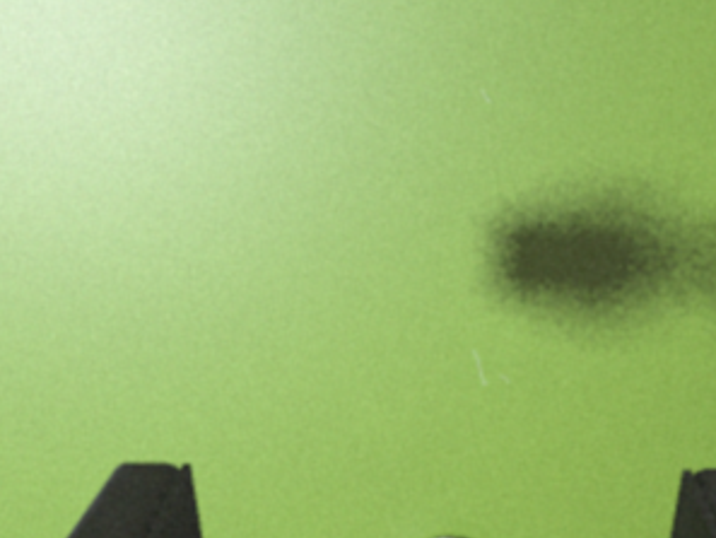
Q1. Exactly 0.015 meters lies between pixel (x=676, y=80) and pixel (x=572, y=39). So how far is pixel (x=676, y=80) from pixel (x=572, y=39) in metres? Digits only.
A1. 0.015

